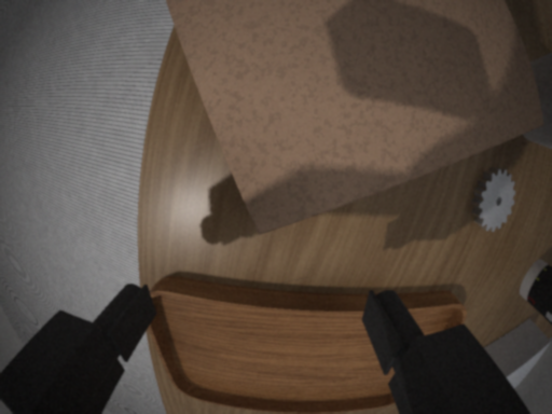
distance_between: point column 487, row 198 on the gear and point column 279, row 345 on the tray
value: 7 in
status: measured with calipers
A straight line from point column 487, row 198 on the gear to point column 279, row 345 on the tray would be 7 in long.
